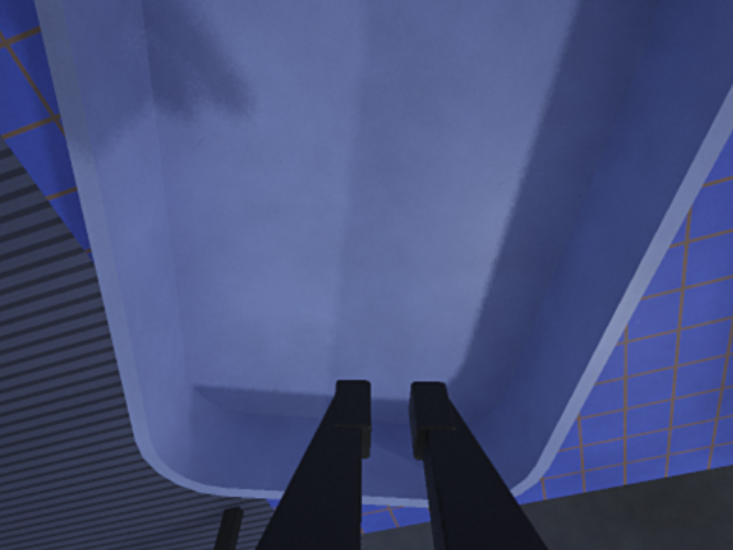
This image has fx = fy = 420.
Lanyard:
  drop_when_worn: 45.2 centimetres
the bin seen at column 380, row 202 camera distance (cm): 21.4
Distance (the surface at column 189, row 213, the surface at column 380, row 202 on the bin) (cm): 9.7
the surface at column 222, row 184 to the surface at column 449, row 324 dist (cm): 14.8
